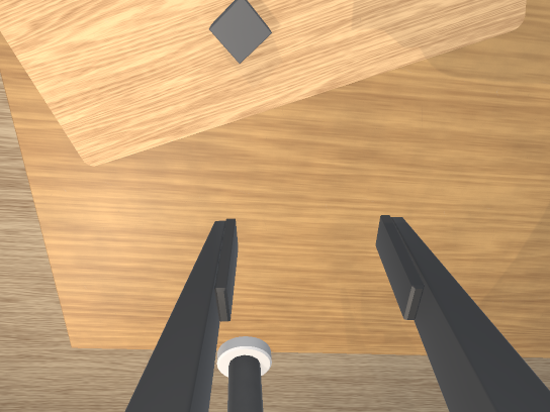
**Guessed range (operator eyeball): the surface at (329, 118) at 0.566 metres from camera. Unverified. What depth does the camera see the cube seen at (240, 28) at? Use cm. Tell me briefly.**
Measured from the camera, the cube seen at (240, 28) is 31.2 cm away.

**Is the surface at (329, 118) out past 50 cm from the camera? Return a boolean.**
false

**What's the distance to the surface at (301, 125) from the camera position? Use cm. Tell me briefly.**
The distance from the camera to the surface at (301, 125) is 40.7 cm.

